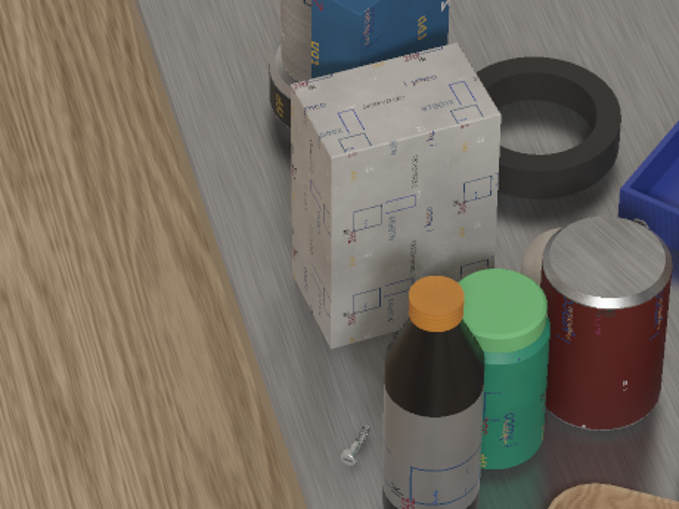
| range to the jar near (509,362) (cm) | 204 |
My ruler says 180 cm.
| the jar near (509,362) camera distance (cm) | 180 |
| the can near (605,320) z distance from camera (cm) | 182 |
